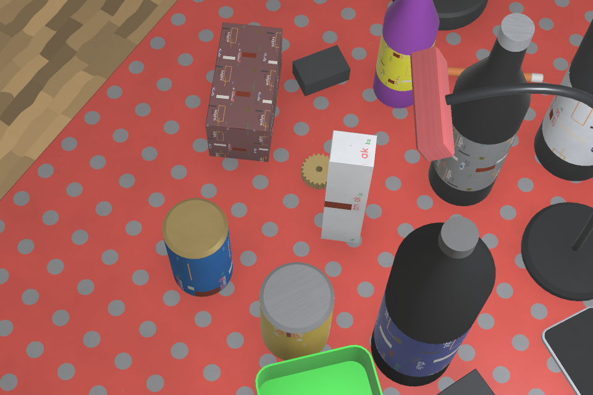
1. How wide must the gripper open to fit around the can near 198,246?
I'd put it at 6.3 centimetres.
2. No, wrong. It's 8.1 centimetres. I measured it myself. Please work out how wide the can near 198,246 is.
8.1 centimetres
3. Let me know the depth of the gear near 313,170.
145.9 centimetres.
